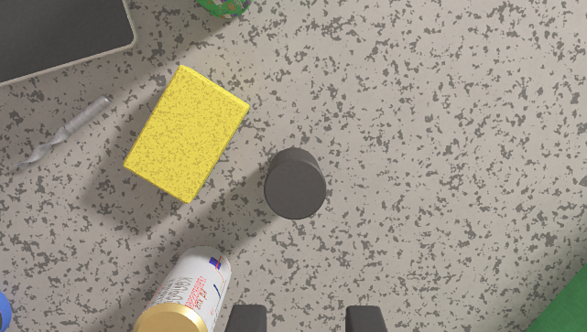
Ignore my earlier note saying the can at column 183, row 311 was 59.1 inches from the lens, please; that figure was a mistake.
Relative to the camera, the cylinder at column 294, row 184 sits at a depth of 13.5 inches.
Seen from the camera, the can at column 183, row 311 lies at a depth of 12 inches.
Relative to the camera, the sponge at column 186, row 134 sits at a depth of 15 inches.
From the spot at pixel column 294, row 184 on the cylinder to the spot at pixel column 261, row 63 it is 5.1 inches.
